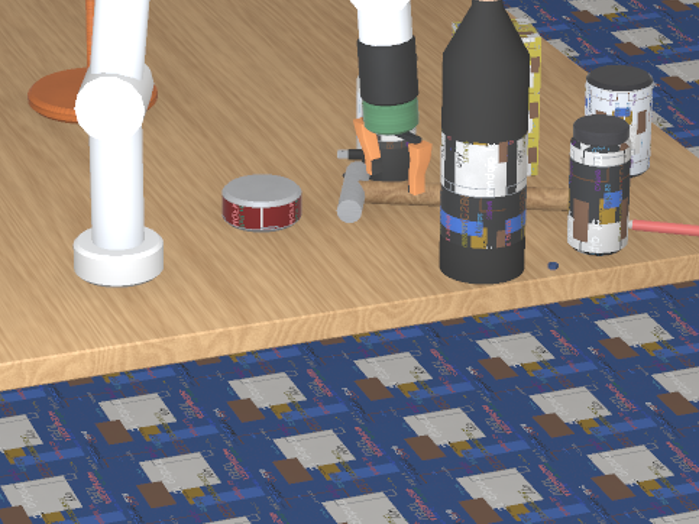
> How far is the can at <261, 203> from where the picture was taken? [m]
3.22 meters
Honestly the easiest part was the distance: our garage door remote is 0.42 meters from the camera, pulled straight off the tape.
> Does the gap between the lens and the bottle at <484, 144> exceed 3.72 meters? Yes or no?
No
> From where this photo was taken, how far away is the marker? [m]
3.23 meters
